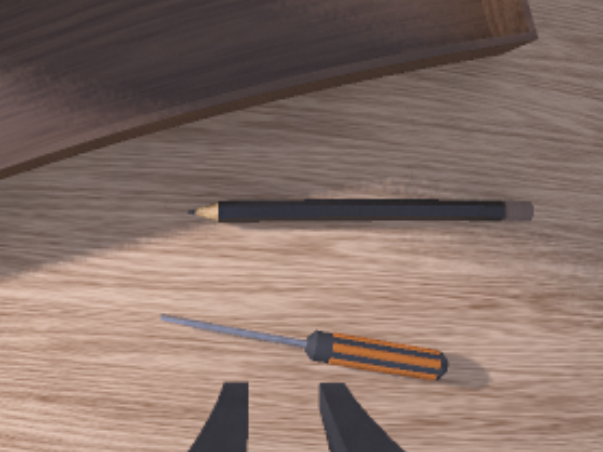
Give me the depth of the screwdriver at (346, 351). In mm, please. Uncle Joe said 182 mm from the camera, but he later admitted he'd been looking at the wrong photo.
231 mm
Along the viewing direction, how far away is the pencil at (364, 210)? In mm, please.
231 mm
